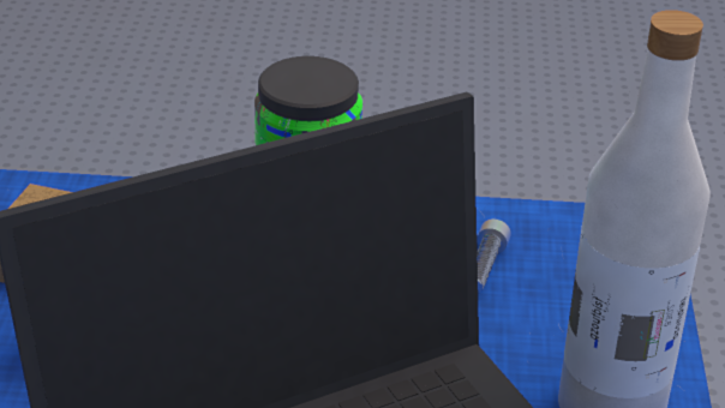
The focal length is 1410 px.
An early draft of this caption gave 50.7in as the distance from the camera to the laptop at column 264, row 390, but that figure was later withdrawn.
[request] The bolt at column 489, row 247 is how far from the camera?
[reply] roughly 43.4in
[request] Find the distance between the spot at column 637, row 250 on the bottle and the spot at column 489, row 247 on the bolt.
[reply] roughly 9.8in
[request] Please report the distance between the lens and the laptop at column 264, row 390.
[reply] roughly 37.2in
